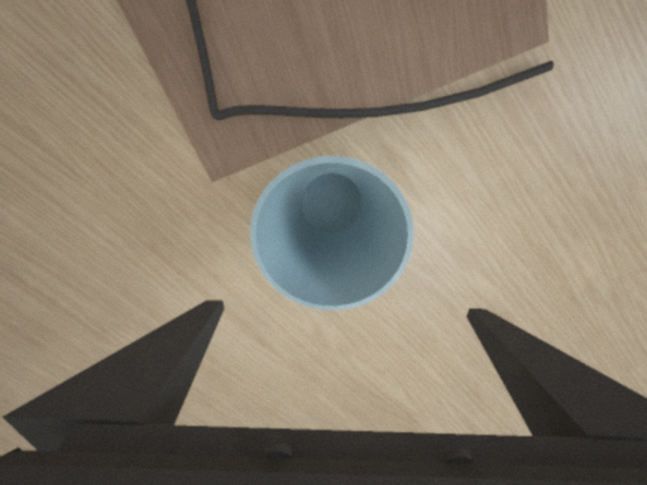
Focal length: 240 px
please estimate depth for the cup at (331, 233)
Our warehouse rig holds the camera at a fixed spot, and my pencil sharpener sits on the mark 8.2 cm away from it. 22.5 cm
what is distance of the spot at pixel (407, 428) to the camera 32.1 cm
